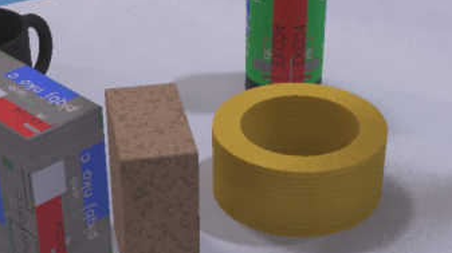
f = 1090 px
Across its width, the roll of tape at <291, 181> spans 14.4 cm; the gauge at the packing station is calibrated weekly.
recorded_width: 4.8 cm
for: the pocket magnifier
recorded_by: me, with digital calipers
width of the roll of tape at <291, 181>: 14.4 cm.
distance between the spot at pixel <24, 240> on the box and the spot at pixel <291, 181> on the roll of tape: 31.5 cm.
